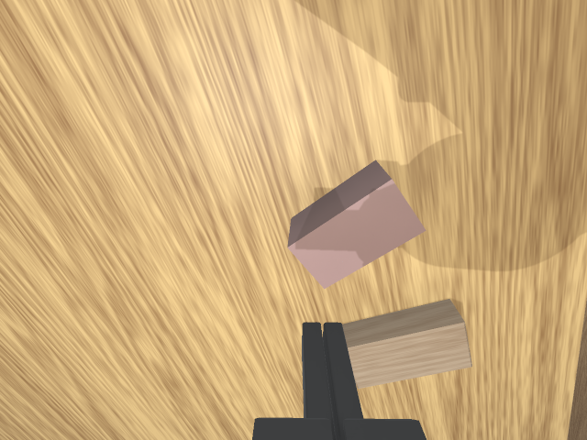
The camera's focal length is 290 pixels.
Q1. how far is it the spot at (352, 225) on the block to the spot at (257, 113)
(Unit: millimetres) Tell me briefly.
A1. It's about 92 mm.

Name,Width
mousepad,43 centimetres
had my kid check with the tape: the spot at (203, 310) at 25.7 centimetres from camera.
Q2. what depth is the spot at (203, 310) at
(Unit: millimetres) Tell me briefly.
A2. According to the information above, 257 mm.

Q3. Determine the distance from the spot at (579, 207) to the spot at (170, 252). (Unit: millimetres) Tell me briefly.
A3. Straight line: 298 mm.

